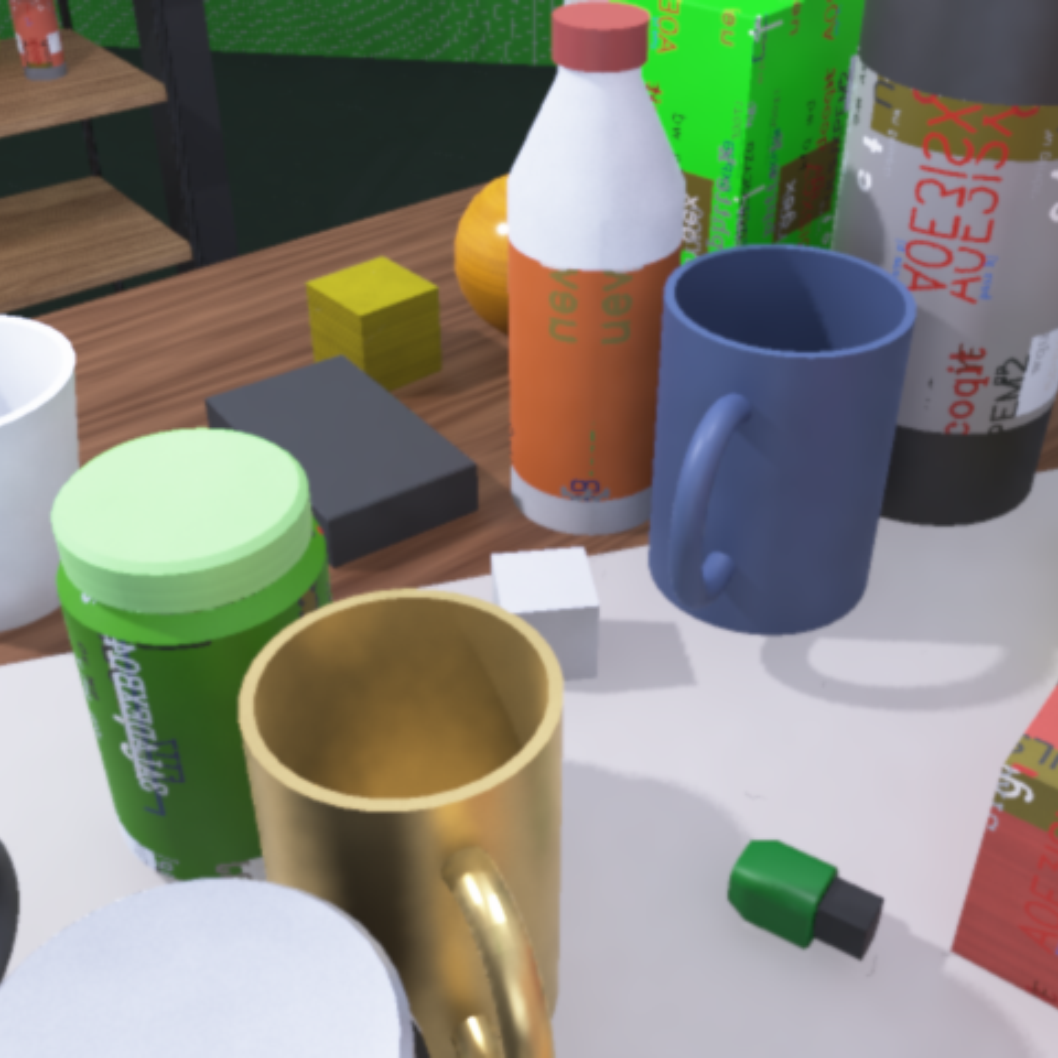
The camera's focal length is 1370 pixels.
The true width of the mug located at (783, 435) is 7.3 cm.
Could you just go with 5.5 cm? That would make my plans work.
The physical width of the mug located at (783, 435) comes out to 7.3 cm.
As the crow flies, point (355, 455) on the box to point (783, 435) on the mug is 17 cm.
